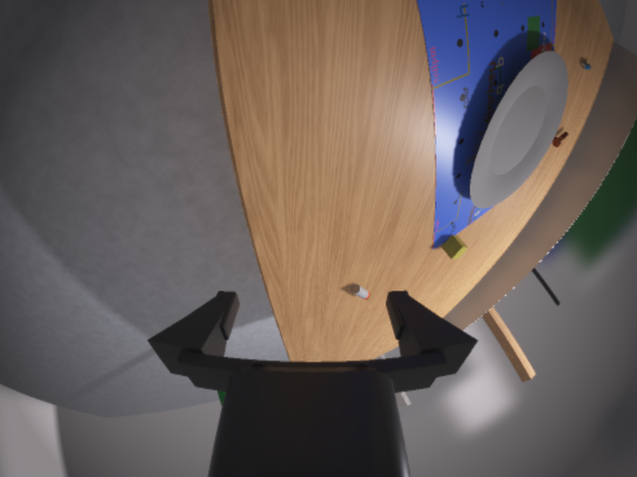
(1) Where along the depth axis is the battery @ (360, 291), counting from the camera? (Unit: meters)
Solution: 0.345 metres
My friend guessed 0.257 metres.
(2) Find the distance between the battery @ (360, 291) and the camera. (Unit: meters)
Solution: 0.345 metres
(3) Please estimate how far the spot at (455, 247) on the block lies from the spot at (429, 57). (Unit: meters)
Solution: 0.308 metres
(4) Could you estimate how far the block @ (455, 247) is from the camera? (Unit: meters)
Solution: 0.367 metres
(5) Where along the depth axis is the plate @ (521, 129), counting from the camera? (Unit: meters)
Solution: 0.234 metres
